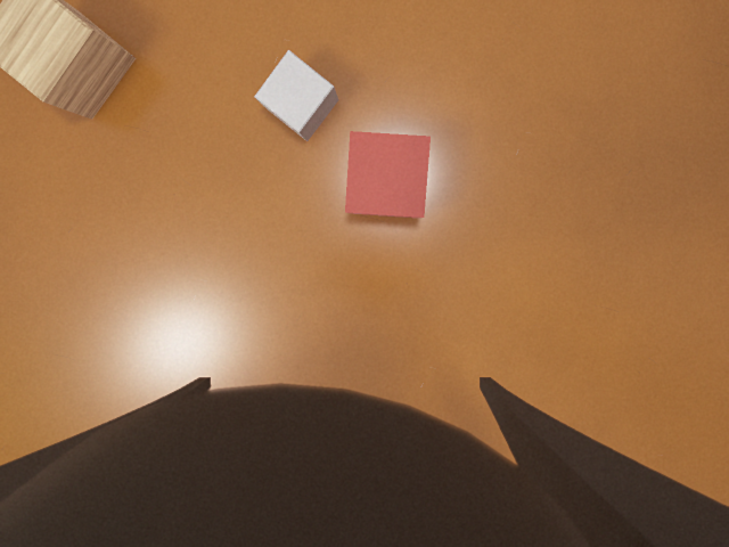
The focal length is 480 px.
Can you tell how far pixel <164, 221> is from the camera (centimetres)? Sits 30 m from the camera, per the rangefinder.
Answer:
I think there's been a mix-up: it looks like 30 centimetres, not 30 m.
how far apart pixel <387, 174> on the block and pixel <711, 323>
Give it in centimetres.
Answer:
That's roughly 21.8 centimetres.
